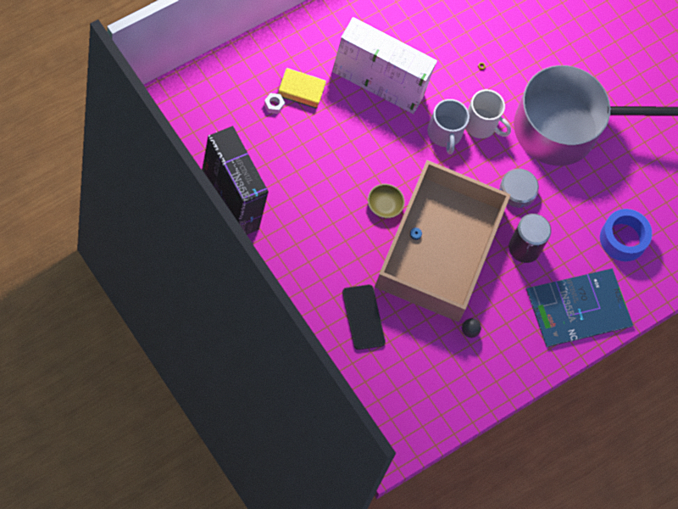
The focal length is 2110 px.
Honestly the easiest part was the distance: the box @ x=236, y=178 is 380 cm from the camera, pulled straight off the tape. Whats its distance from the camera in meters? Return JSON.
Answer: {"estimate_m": 3.8}
